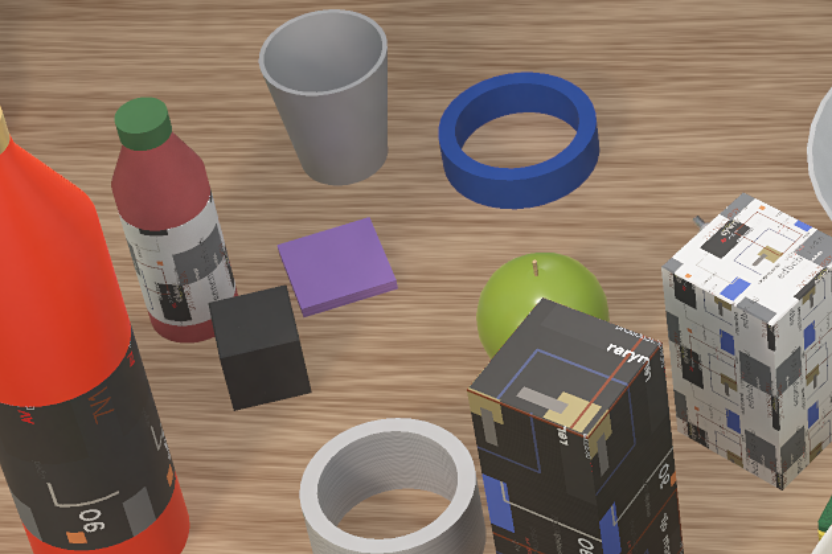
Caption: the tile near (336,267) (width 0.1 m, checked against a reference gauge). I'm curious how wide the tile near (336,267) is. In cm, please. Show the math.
Actual size ≈ 10.0 cm (from the question)
So the width is 10.0 cm.
